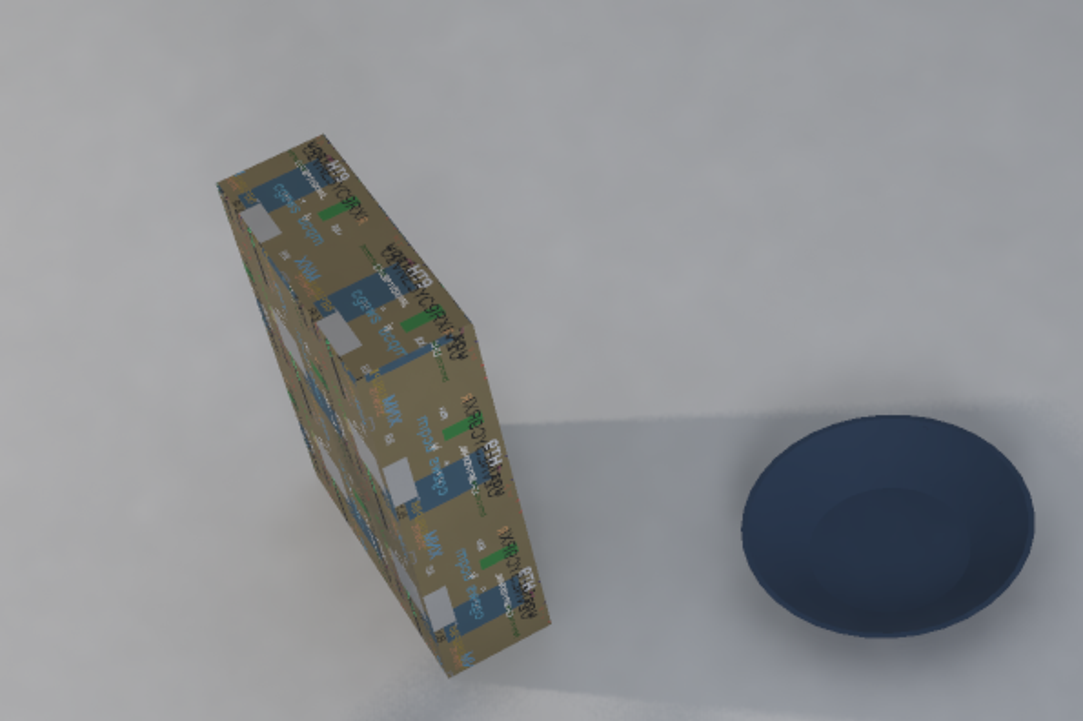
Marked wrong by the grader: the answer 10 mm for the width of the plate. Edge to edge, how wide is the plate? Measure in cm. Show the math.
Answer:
Depth ~ 115.6 cm
Edge pixels: (741, 527), (1032, 527)
Size in pixels = 1032 - 741 = 291 px
Focal length ~ 2360 px
Actual size = depth * size in pixels / focal length = 115.6 * 291 / 2360 = 14.3 cm
